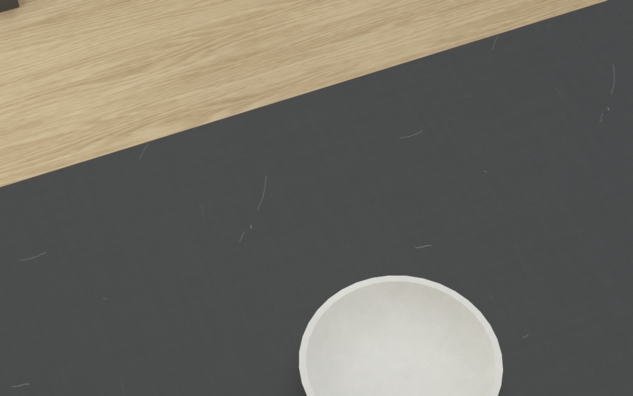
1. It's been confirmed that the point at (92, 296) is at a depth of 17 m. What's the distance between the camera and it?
17 m can't be right. It looks like about 0.627 m.
